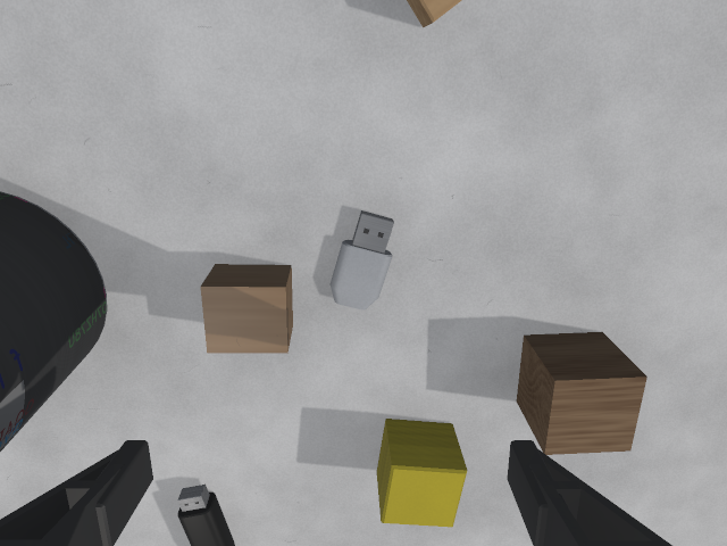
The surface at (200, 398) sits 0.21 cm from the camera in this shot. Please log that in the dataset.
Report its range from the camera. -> 0.21 cm can't be right. It looks like about 0.206 m.
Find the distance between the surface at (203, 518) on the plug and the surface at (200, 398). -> 0.053 m
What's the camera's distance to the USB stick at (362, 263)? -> 0.179 m
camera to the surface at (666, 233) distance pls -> 0.187 m
